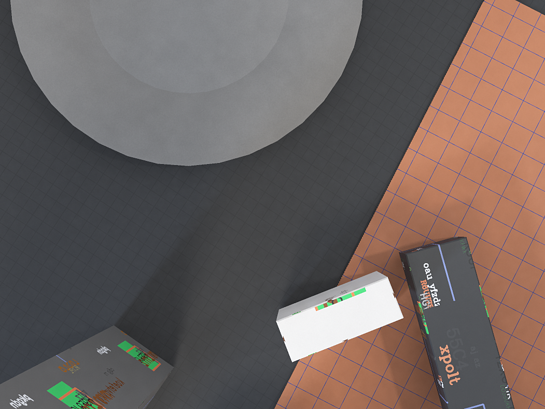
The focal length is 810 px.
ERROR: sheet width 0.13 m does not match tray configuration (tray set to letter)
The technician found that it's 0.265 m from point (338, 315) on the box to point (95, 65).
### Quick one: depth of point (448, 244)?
0.575 m

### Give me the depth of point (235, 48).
0.623 m

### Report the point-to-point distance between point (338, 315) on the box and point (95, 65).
0.265 m

